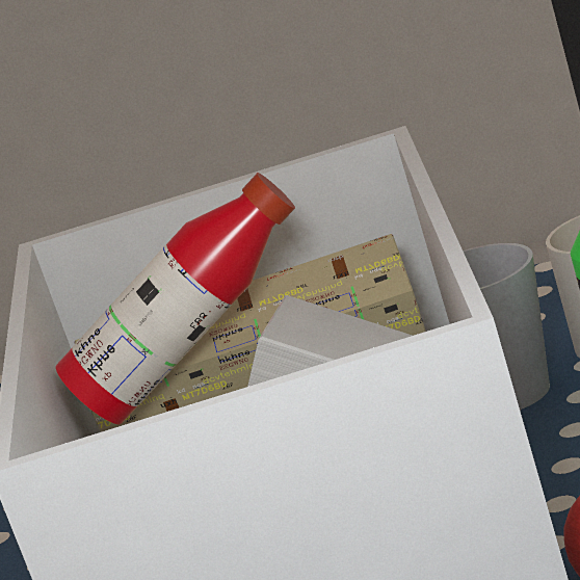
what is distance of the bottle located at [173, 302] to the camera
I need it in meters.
1.33
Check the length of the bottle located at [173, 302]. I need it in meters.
0.17
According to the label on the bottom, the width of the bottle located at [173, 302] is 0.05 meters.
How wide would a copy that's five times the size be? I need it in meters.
0.25
